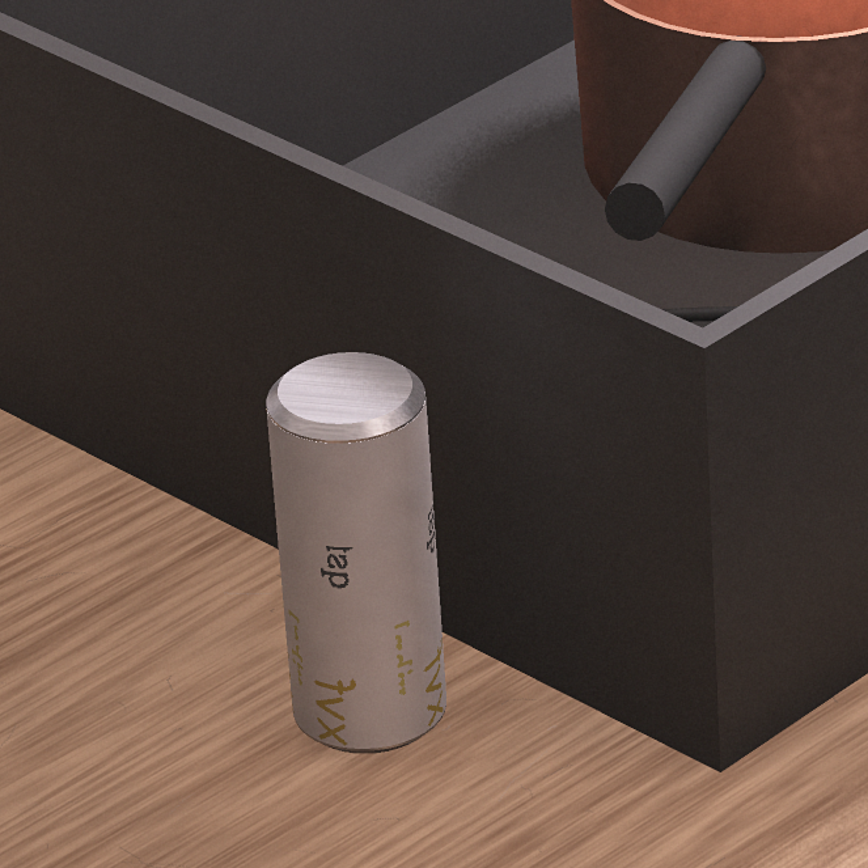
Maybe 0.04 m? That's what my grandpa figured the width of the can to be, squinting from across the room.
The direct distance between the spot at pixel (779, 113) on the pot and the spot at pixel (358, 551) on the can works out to 0.36 m.
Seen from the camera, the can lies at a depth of 1.95 m.
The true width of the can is 0.05 m.
